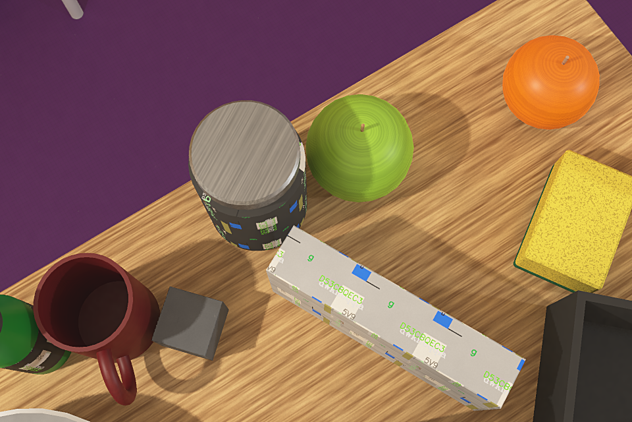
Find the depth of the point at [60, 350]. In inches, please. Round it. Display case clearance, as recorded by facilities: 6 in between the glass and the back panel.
Around 22 in.
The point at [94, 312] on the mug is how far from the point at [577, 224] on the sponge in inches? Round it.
Around 15 in.
